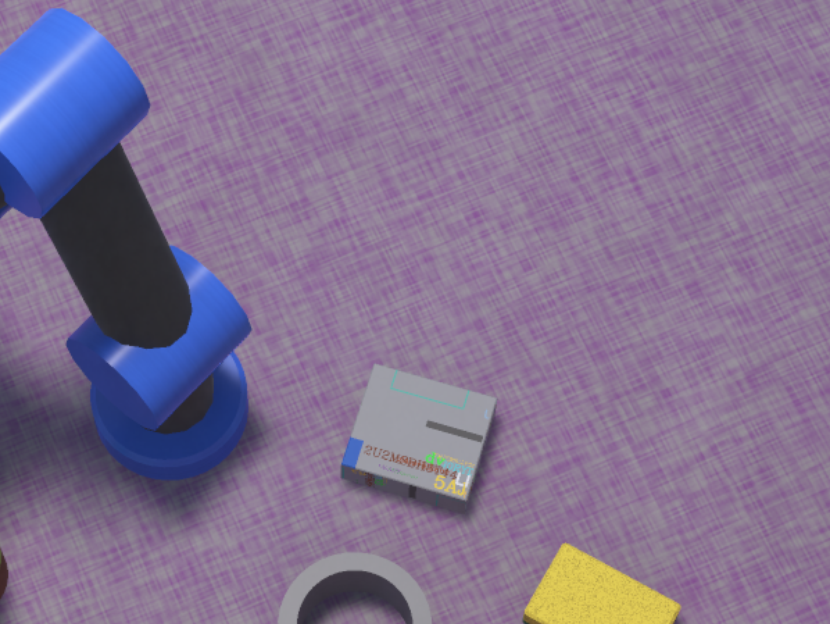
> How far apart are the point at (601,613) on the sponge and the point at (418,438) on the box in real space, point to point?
0.6 feet.
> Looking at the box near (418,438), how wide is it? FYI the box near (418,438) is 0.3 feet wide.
0.3 feet.
